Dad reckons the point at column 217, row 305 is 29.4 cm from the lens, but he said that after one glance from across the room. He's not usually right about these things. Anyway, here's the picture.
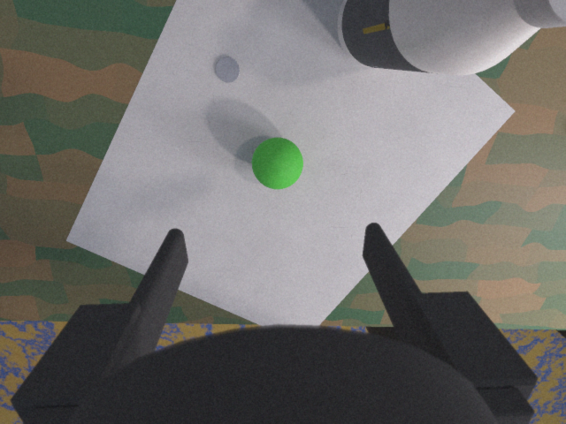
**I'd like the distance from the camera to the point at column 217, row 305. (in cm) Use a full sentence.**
Seen from the camera, the point at column 217, row 305 lies at a depth of 35.4 centimetres.

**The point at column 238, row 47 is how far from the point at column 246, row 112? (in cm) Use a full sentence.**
Going straight from the point at column 246, row 112 to the point at column 238, row 47 covers 4.9 centimetres.

